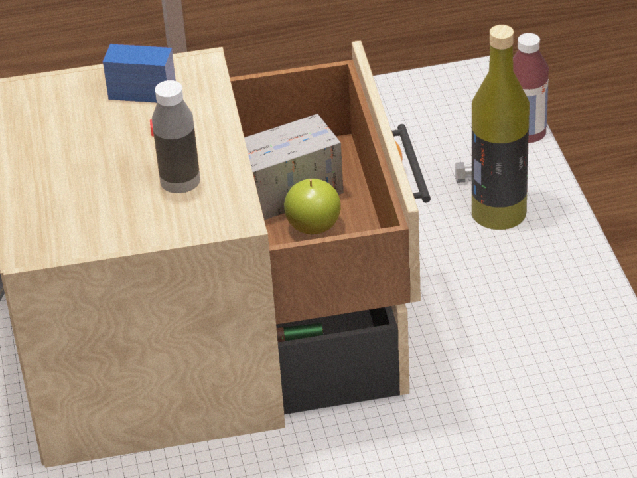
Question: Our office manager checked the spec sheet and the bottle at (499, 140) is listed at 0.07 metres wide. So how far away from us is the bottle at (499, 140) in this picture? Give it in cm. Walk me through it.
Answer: Physical size ≈ 7.0 cm, as given
Edges: (472, 126), (528, 127)
Size in pixels = √((528 − 472)² + (127 − 126)²) = 56 px
Focal length ≈ 1910 px
Depth = focal length × physical size / size in pixels = 1910 × 7.0 / 56 = 238.8 cm
